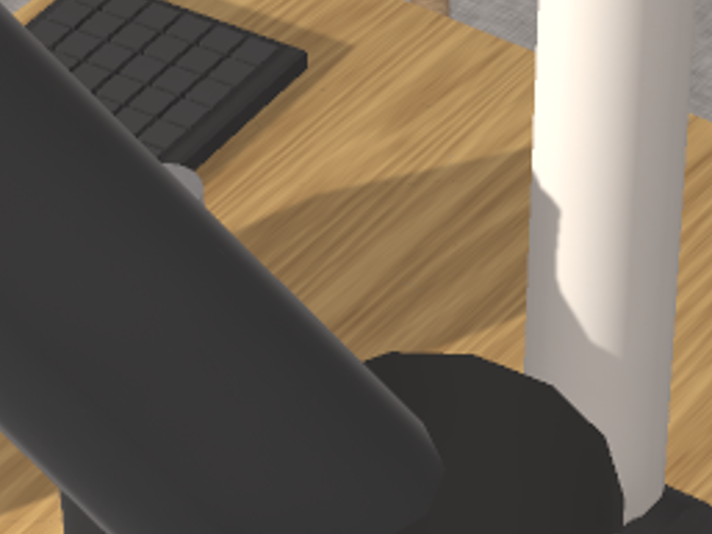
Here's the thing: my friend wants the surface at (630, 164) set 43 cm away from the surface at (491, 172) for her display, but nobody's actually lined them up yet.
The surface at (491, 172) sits 191.1 cm from the camera.
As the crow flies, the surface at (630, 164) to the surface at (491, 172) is 49.5 cm.
